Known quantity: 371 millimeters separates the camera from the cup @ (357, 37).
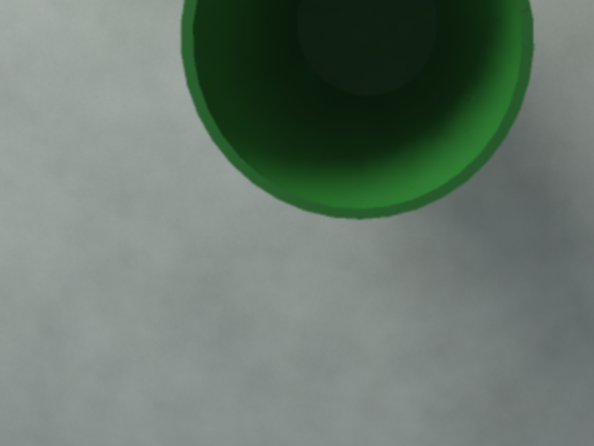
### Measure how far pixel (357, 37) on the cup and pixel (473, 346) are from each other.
It comes to 190 millimeters.

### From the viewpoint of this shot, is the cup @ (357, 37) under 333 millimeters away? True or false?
false

